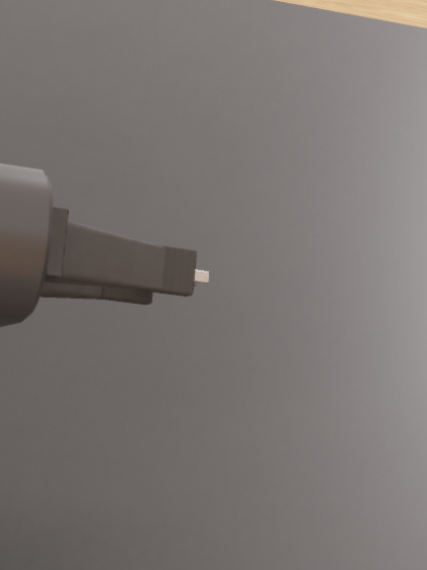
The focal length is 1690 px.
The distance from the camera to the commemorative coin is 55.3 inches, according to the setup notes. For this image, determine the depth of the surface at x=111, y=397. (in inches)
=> Around 29.7 inches.
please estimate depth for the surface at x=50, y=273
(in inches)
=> I'd estimate 22.9 inches.
